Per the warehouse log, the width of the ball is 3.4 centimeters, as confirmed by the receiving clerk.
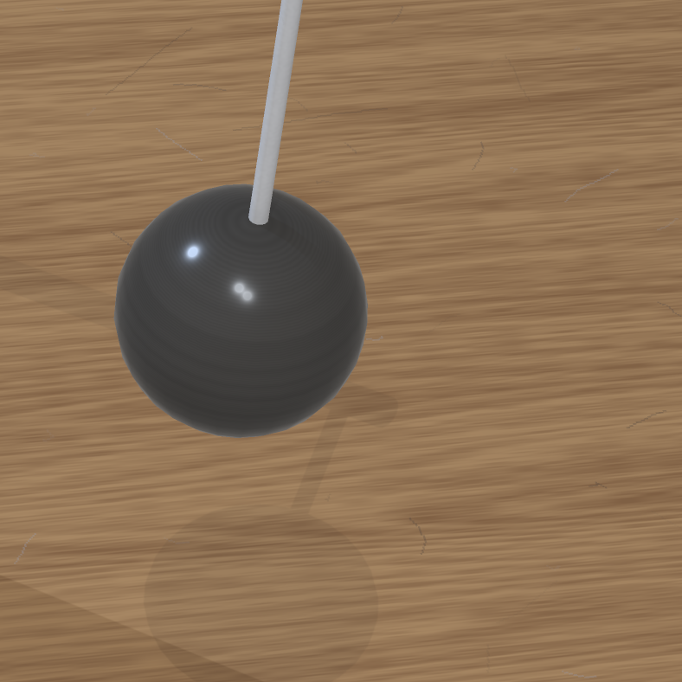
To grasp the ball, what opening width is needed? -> 3.4 centimeters
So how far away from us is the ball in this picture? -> about 53.8 centimeters
